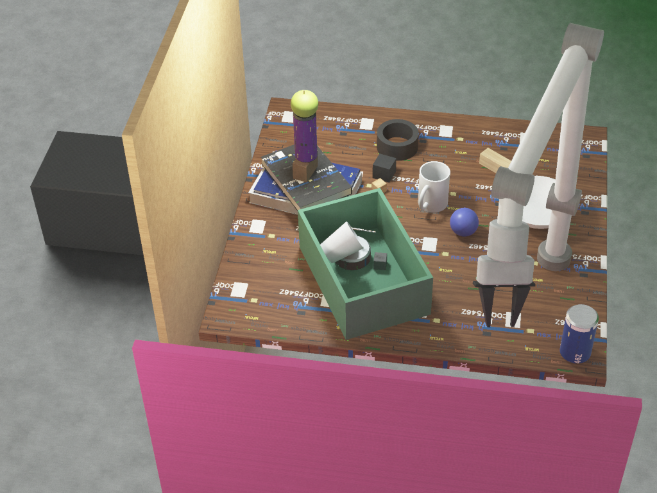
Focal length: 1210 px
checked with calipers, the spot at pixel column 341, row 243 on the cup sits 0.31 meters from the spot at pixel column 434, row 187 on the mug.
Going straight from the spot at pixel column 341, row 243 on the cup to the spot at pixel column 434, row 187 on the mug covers 0.31 meters.
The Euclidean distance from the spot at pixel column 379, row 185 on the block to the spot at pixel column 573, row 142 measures 0.6 meters.
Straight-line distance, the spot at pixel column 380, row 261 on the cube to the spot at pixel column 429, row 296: 0.17 meters.
